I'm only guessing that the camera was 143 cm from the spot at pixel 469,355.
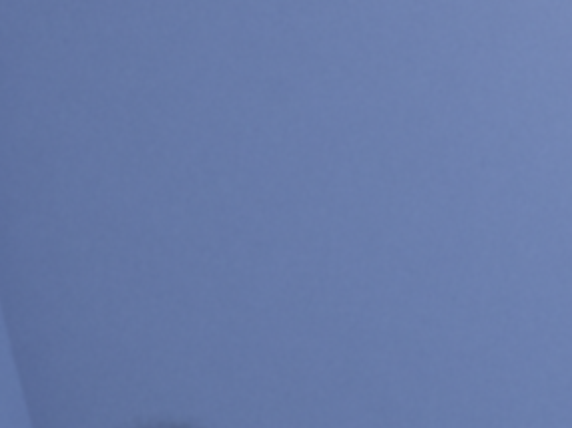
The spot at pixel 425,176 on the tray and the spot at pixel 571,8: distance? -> 4.7 cm
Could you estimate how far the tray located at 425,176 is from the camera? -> 17.3 cm
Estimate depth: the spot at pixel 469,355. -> 18.7 cm
